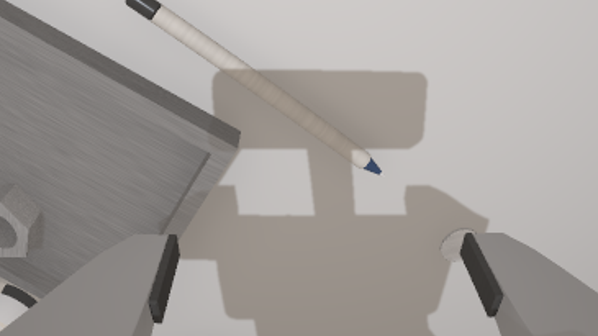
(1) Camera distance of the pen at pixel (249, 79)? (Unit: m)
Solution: 0.171
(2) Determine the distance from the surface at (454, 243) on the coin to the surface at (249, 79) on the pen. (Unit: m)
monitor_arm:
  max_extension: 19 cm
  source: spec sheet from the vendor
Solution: 0.129
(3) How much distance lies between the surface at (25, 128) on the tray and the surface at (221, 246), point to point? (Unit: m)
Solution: 0.107
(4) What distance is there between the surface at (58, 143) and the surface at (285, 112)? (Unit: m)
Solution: 0.101
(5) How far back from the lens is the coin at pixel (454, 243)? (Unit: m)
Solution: 0.222
